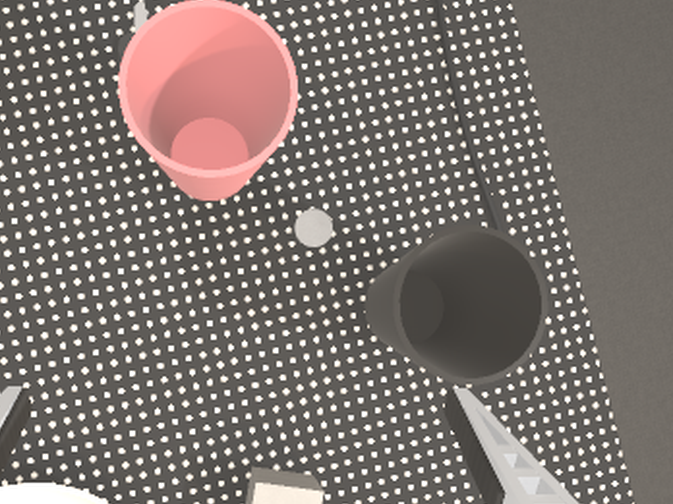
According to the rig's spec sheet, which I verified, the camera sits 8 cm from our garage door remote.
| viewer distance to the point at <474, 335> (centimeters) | 33 |
